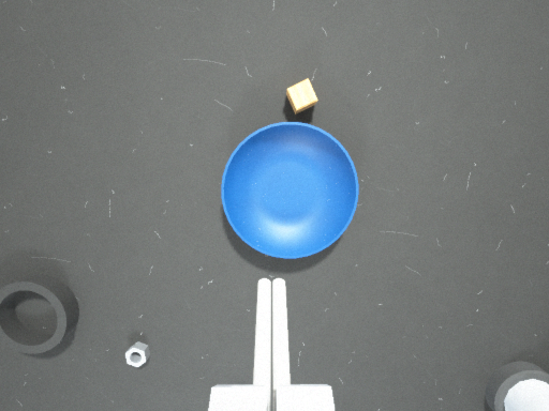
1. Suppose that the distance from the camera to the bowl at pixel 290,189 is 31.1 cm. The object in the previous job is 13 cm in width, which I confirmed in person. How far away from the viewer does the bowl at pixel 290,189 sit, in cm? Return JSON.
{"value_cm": 31.1}
